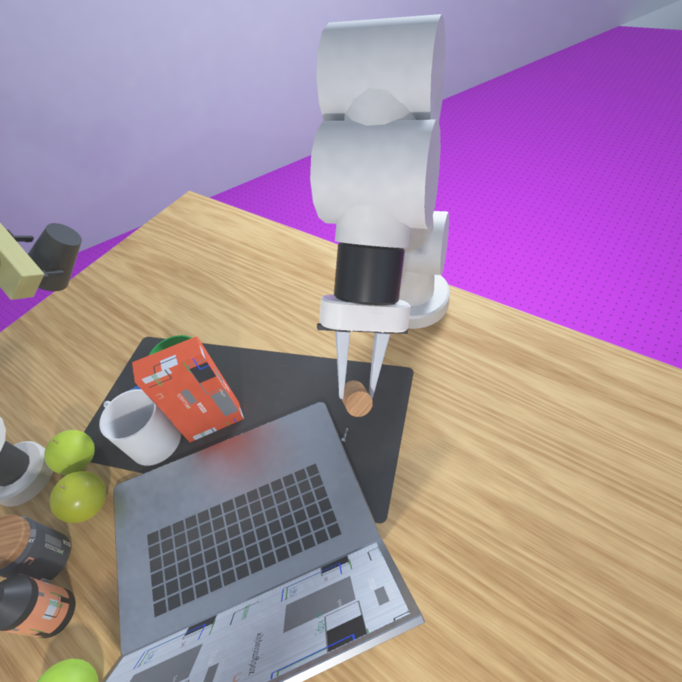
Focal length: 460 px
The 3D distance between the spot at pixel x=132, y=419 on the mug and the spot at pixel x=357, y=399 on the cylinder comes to 458 millimetres.
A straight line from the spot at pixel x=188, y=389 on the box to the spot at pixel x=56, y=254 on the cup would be 436 millimetres long.
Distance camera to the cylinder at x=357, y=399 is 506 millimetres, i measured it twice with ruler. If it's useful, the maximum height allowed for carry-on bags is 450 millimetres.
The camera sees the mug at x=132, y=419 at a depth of 769 millimetres.
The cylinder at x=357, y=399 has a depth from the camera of 506 millimetres.
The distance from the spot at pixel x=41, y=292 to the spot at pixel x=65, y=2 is 1413 millimetres.
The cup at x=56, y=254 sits 860 millimetres from the camera.
